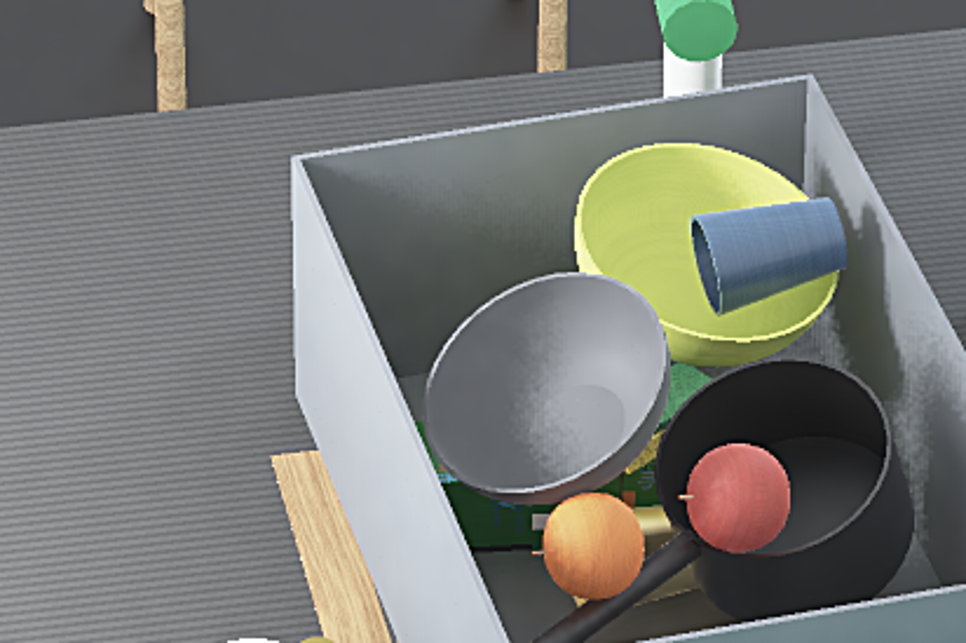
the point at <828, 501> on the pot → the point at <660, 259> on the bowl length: 0.27 m
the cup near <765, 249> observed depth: 4.7 m
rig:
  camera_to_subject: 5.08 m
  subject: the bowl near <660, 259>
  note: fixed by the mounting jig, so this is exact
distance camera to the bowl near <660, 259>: 5.08 m
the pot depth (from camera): 4.9 m
